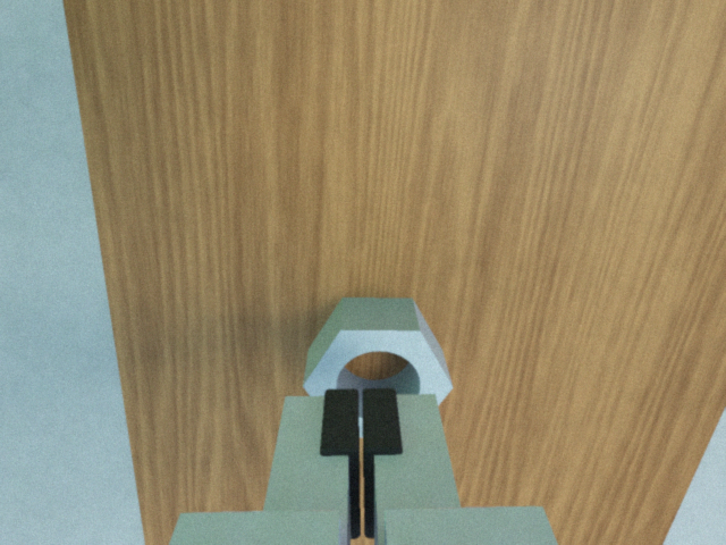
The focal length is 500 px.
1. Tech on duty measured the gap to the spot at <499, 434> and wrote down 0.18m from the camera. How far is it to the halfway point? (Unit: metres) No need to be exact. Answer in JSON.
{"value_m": 0.09}
